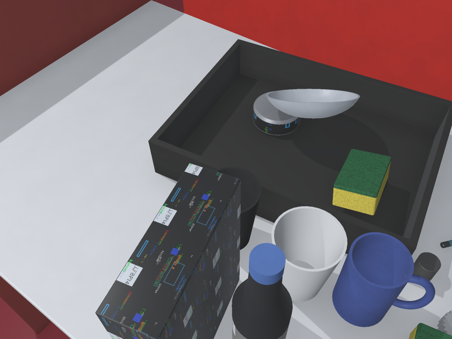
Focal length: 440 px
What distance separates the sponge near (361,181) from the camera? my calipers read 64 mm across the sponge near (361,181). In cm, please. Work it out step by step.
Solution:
Real size ≈ 6.4 cm, as given
Edges: (338, 174), (384, 186)
Size in the image = √((384 - 338)² + (186 - 174)²) = 48 px
Depth = focal length × real size / size in the image = 440 × 6.4 / 48 = 58.7 cm
